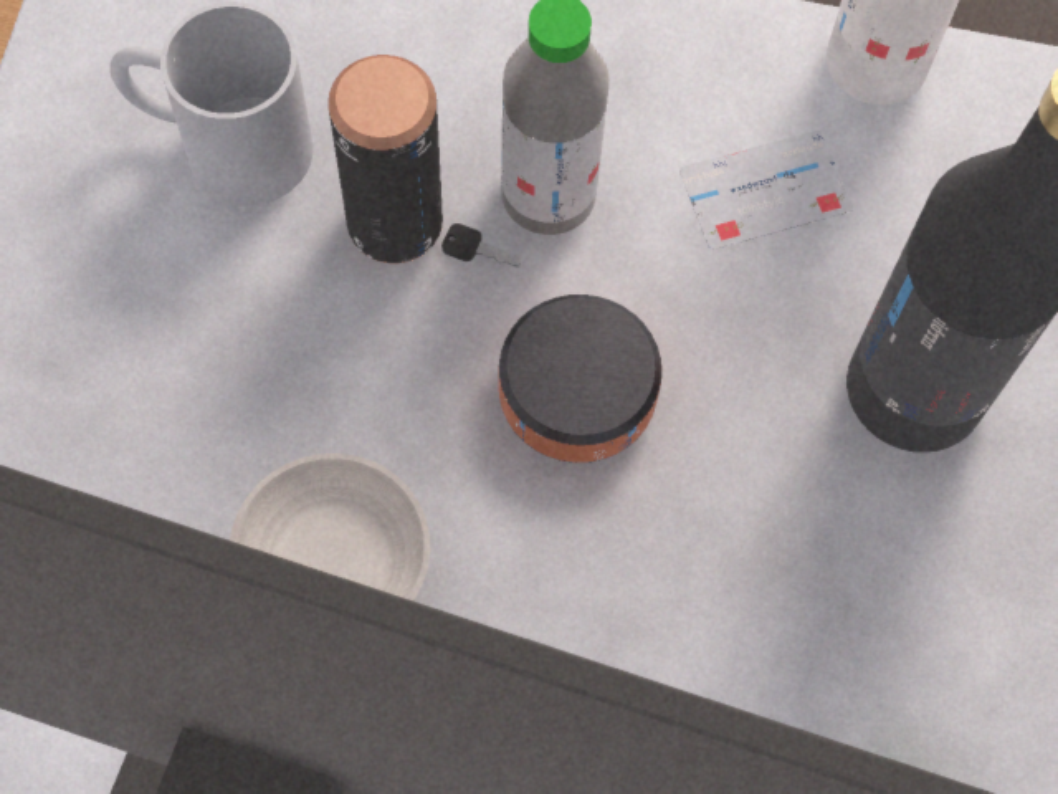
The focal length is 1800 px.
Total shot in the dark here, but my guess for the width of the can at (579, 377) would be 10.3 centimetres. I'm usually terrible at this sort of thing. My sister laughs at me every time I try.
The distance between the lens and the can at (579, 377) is 92.9 centimetres.
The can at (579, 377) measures 8.3 centimetres across.
